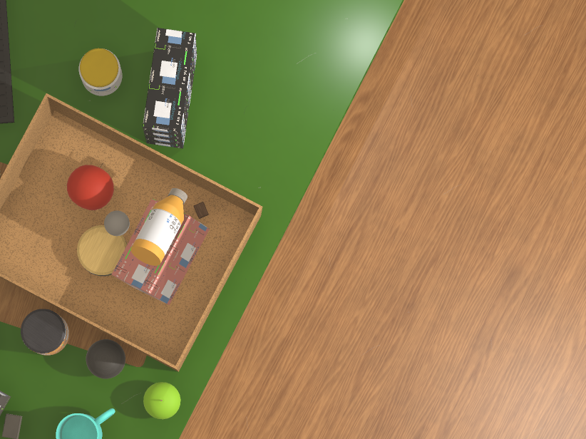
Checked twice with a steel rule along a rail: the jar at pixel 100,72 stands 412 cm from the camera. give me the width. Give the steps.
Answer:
Depth = 412.0 cm (from the question)
Edge pixels: (81, 78), (120, 65)
Span in pixels = √((120 − 81)² + (78 − 65)²) = 41 px
Focal length ≈ 2360 px
Physical span = depth × span in pixels / focal length = 412.0 × 41 / 2360 = 7.2 cm
